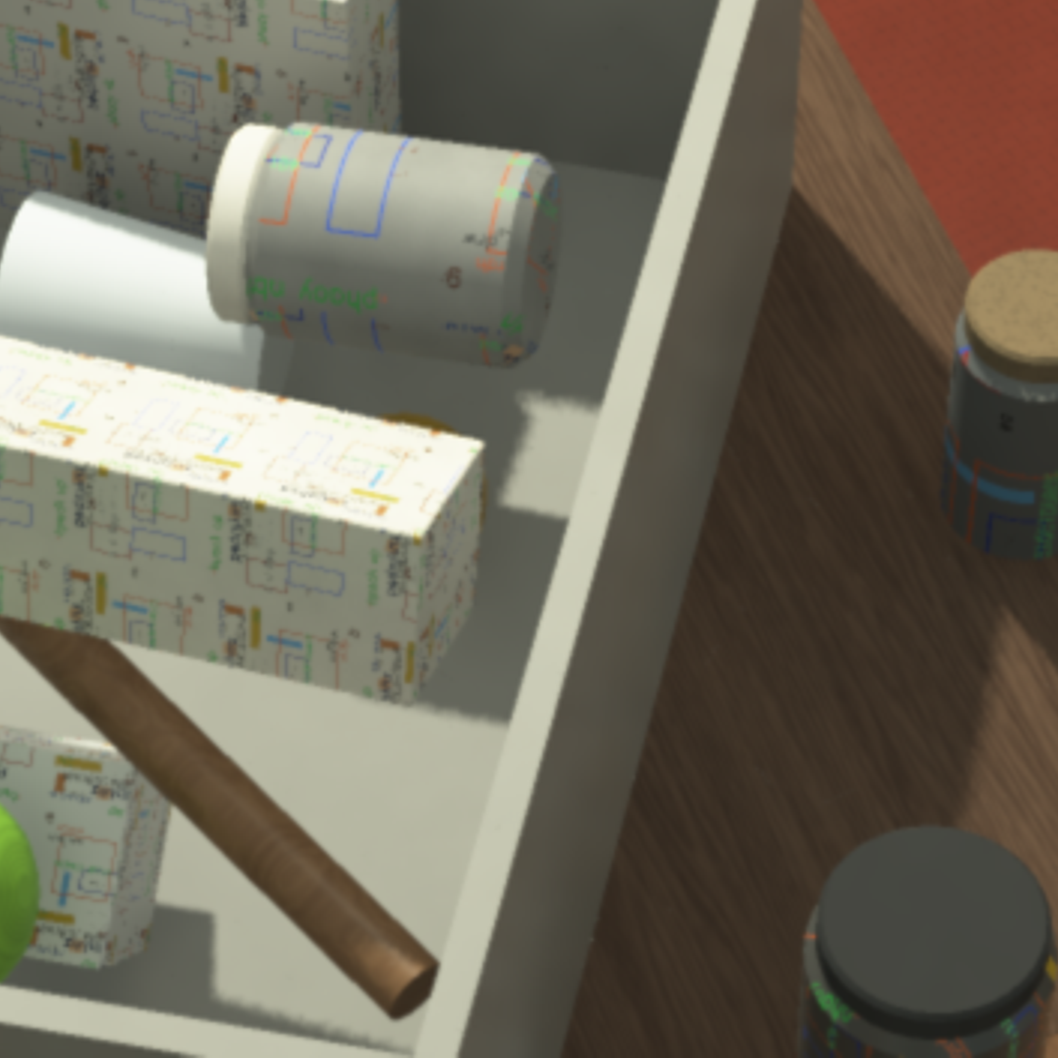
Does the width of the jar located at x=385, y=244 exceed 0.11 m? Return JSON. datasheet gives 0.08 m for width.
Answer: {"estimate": false}
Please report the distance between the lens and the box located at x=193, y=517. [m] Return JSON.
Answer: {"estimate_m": 1.61}
